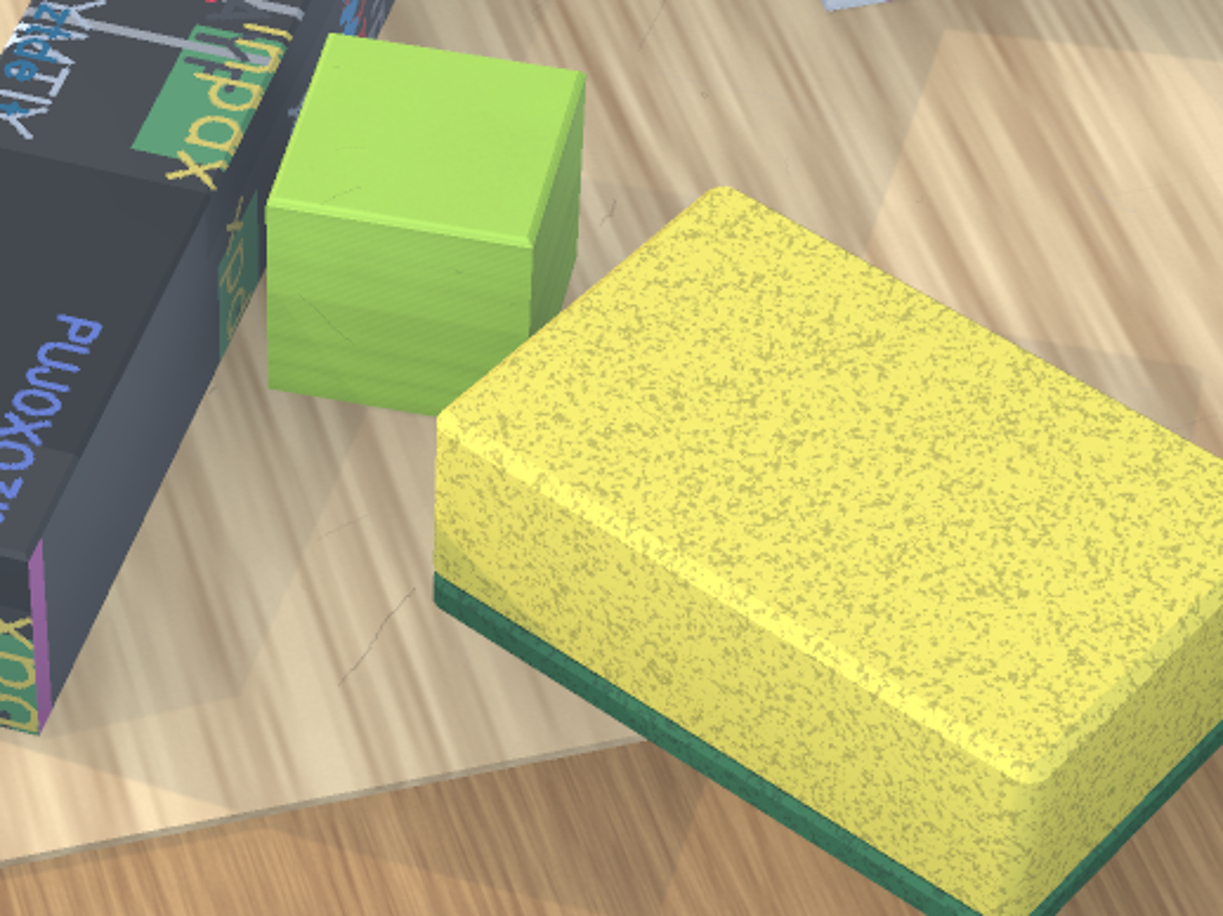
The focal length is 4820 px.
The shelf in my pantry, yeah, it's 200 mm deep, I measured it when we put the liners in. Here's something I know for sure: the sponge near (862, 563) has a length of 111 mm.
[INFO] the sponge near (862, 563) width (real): 75 mm
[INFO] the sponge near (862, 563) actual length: 111 mm
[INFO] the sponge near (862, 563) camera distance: 652 mm
